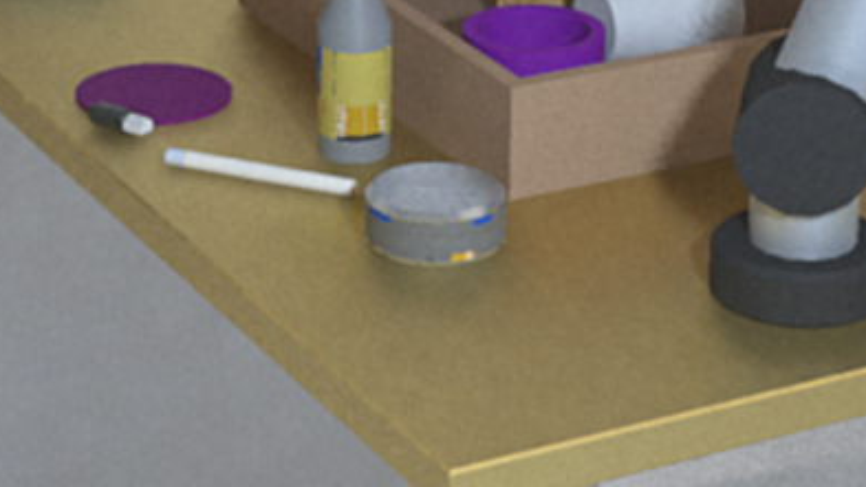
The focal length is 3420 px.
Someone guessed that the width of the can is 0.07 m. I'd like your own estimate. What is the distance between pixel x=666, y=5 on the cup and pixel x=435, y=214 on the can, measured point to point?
0.34 m.
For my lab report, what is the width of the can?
0.08 m.
